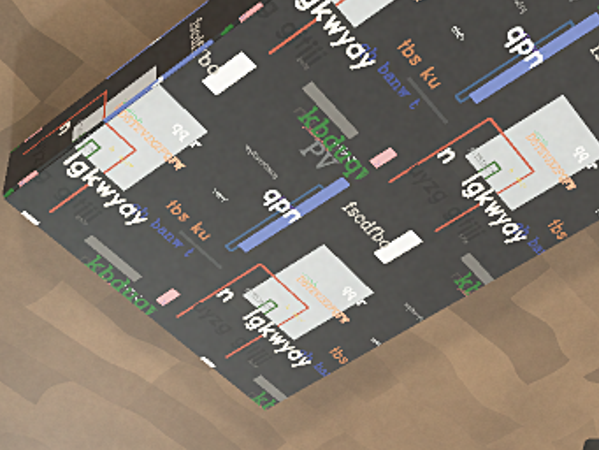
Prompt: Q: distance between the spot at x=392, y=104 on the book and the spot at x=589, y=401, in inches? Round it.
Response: 7

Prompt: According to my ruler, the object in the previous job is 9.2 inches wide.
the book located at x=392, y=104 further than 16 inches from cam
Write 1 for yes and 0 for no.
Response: 0

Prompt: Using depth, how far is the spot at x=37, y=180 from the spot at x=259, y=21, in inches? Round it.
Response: 3

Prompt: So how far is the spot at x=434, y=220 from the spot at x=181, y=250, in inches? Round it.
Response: 3

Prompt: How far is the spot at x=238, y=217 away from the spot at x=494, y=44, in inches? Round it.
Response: 3

